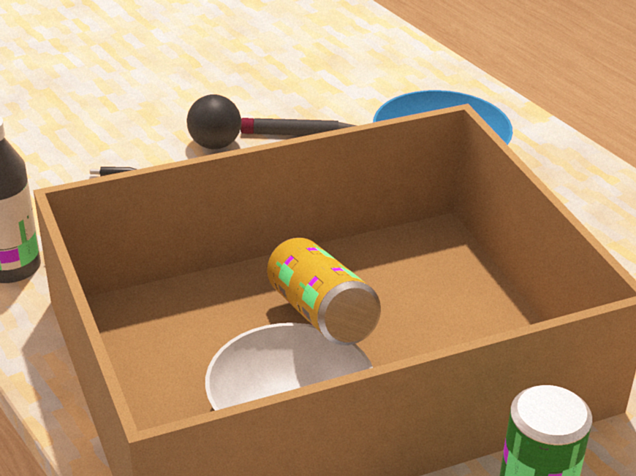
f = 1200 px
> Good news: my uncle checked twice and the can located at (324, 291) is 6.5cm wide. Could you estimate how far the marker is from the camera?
About 162cm.
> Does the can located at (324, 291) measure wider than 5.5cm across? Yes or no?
Yes.
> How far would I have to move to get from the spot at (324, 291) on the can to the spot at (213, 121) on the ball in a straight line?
About 44.6cm.
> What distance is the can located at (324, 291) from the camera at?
About 118.8cm.
